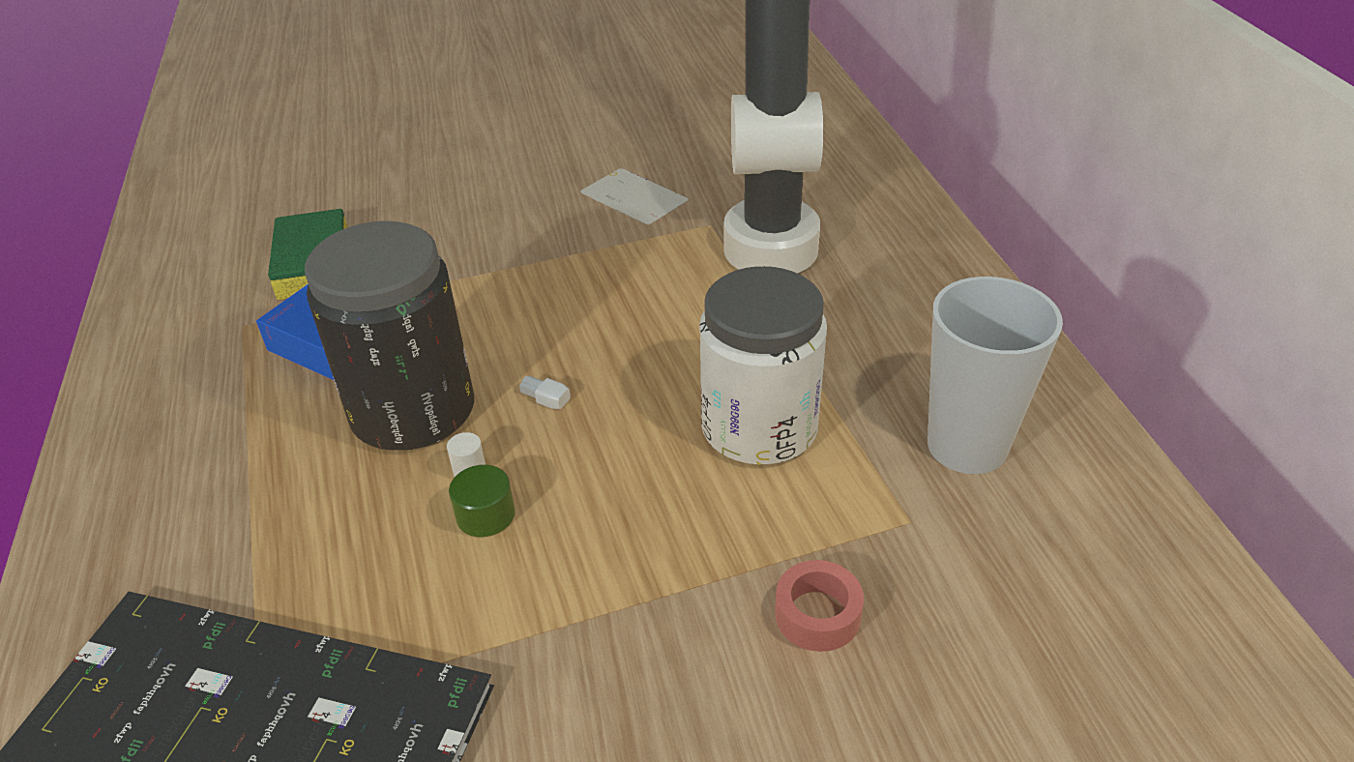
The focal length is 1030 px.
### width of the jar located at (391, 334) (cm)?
approximately 8.3 centimeters

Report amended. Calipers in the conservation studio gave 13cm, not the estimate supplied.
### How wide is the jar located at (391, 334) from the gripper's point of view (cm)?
13 centimeters

